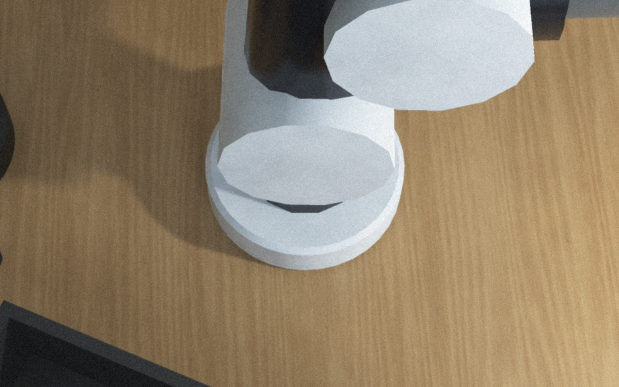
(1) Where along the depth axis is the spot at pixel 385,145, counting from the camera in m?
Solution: 0.716 m.
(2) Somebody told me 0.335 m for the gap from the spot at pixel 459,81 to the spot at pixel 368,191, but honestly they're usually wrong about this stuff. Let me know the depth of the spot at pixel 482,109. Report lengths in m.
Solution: 0.92 m, roughly.
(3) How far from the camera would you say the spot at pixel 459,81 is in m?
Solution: Roughly 0.642 m from the viewpoint.
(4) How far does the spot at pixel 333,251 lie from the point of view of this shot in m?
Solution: I'd estimate 0.833 m.
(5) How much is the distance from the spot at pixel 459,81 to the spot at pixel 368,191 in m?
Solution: Close to 0.145 m.
